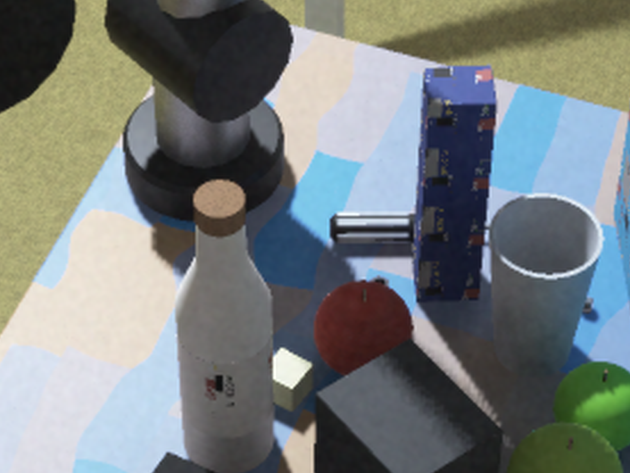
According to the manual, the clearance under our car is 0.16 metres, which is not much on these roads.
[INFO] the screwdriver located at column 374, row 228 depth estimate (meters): 1.58
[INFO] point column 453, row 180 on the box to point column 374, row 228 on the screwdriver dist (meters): 0.13
